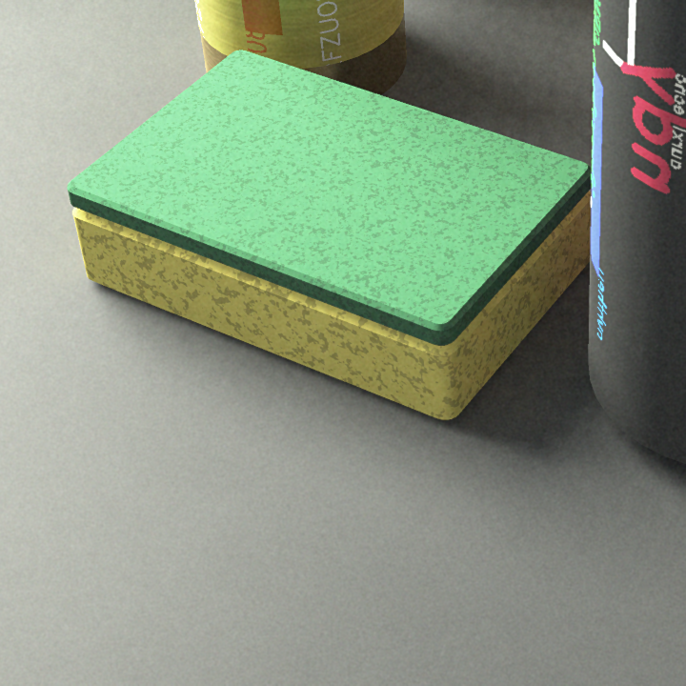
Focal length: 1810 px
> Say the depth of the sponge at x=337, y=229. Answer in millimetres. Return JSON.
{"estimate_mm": 386}
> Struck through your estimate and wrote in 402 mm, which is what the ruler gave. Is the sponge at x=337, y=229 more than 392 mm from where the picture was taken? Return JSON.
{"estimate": true}
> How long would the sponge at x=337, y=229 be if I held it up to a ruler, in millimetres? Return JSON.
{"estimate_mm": 108}
